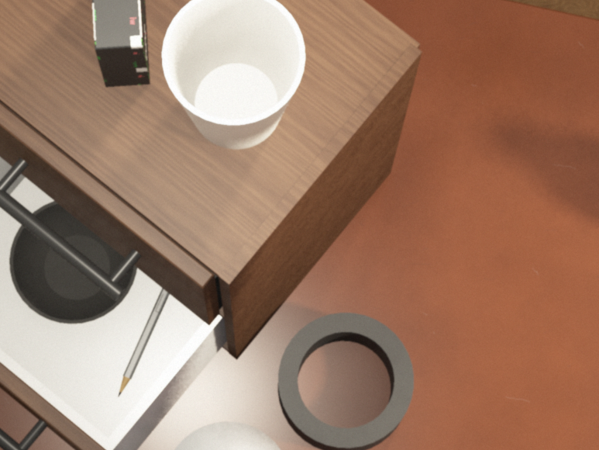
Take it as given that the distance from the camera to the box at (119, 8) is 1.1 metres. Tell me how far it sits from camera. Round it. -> Based on your figure, 1.1 metres.
